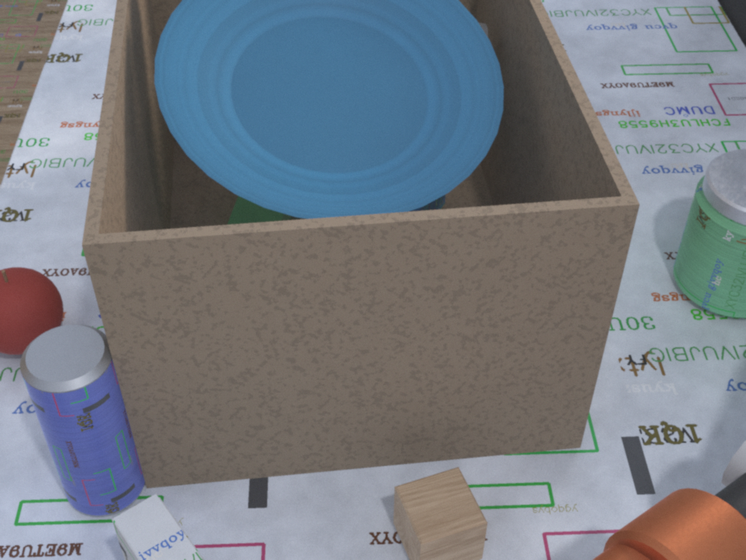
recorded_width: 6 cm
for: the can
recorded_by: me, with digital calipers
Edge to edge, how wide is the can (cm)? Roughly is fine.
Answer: According to the information above, 6 cm.
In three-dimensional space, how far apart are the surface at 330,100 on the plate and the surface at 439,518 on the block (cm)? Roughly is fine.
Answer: I get 36 cm.
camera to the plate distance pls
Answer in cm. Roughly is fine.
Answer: That's 85 cm.
